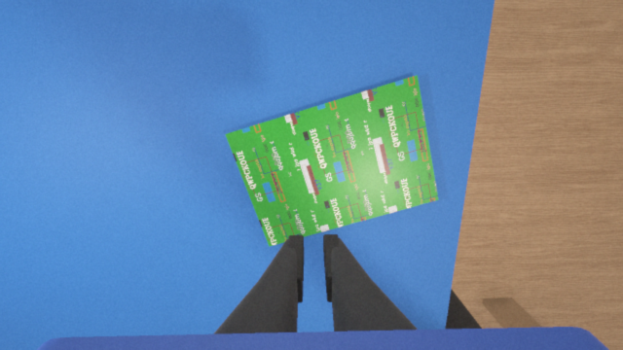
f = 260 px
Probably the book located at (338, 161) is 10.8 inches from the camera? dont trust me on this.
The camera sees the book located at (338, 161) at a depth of 12.9 inches.
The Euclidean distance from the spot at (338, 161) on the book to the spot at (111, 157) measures 11.5 inches.
